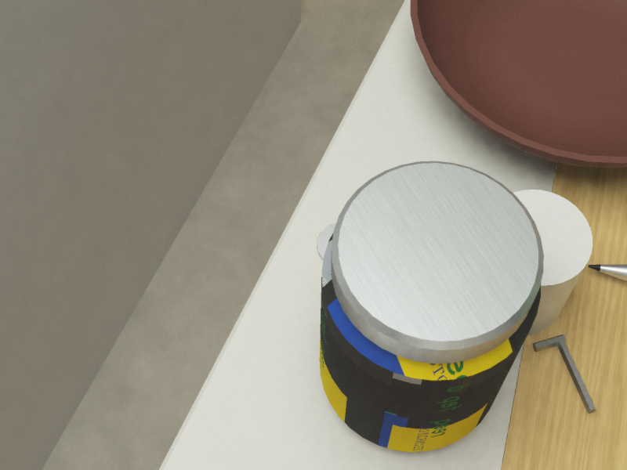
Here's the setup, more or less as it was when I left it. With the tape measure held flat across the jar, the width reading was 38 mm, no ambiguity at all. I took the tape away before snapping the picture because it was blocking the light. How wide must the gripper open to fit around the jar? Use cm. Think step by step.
Physical span: about 3.8 cm (given)
No estimate is needed, so the answer is 3.8 cm.
